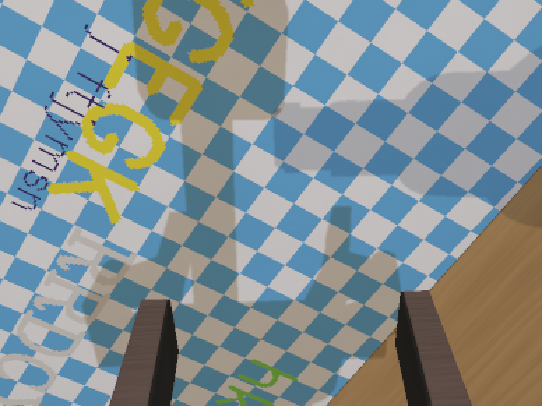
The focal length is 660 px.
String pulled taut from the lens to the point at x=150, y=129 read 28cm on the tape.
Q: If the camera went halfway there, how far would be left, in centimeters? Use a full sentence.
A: It works out to 14cm.
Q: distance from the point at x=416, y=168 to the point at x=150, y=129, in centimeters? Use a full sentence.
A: As the crow flies, the point at x=416, y=168 to the point at x=150, y=129 is 11.8cm.
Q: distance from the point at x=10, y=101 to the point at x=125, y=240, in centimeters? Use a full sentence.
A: The straight-line distance between the point at x=10, y=101 and the point at x=125, y=240 is 8cm.
